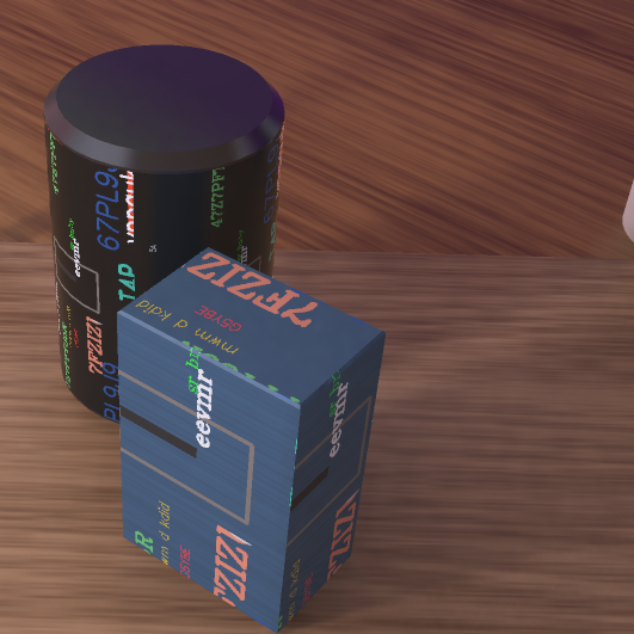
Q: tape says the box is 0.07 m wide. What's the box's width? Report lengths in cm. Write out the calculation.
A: Actual size ≈ 7.0 cm (from the question)
No estimate is needed, so the answer is 7.0 cm.
